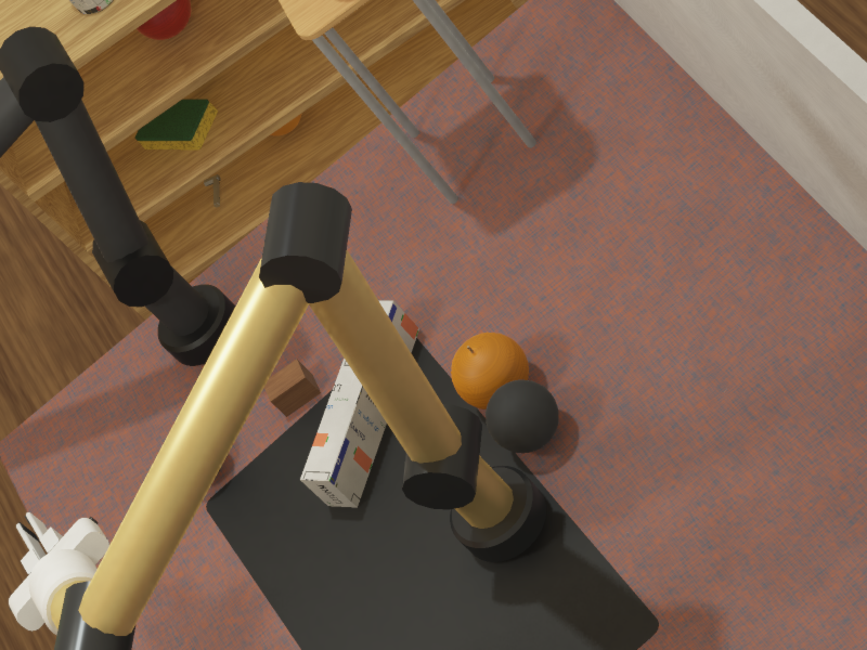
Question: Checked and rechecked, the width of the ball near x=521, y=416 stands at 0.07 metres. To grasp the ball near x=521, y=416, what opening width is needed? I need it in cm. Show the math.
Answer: Real span ~ 7.0 cm, as given
Answer: 7.0 cm
